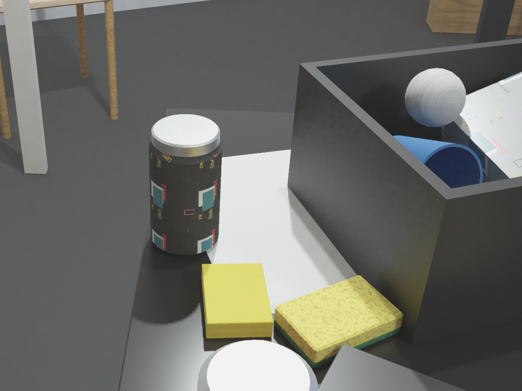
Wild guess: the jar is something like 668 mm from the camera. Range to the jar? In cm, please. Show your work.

Physical size ≈ 7.6 cm
Edge pixels: (150, 185), (220, 185)
Size in the image = 220 - 150 = 70 px
Focal length ≈ 730 px
Depth = focal length * physical size / size in the image = 730 * 7.6 / 70 = 79.3 cm
